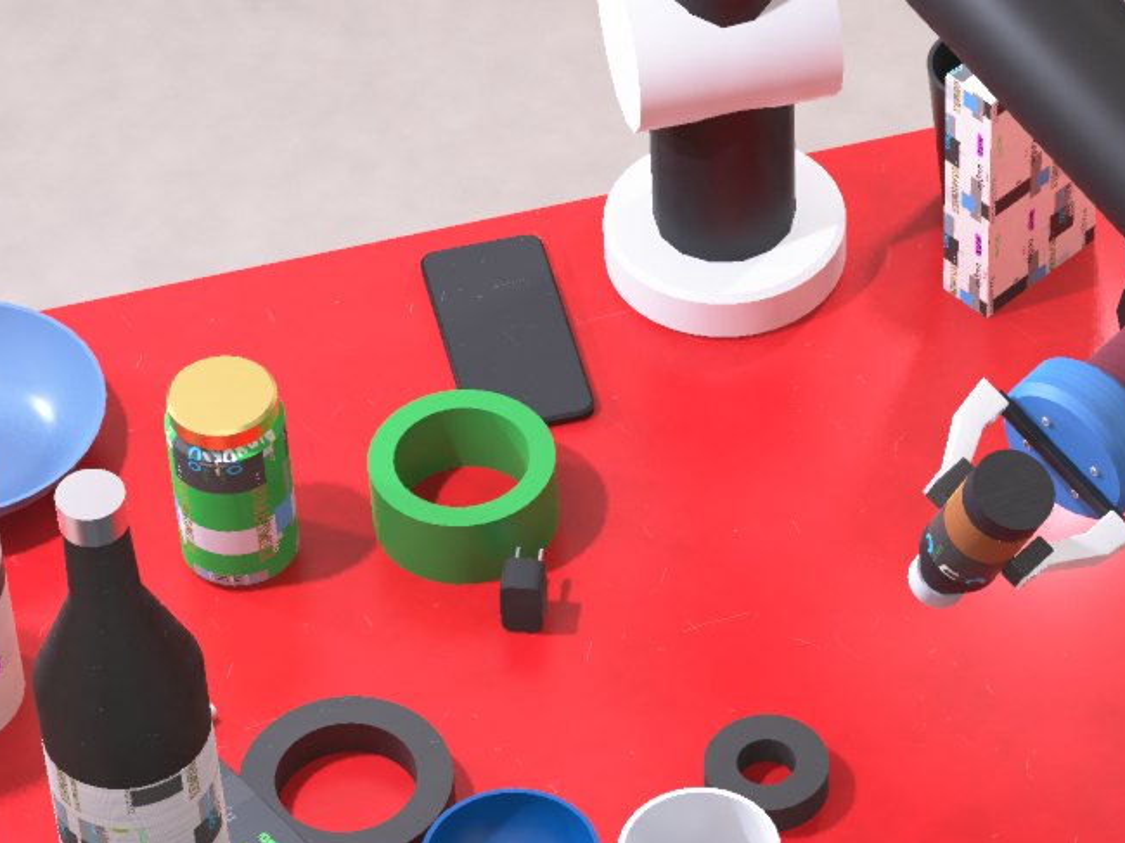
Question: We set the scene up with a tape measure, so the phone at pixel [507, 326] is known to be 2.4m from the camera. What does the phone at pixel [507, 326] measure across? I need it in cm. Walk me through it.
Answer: Depth ≈ 240.0 cm (your figure)
Edges: (448, 355), (566, 316)
Size in pixels = √((566 - 448)² + (355 - 316)²) = 124 px
Focal length ≈ 5460 px
Actual size = depth · size in pixels / focal length = 240.0 · 124 / 5460 = 5.5 cm
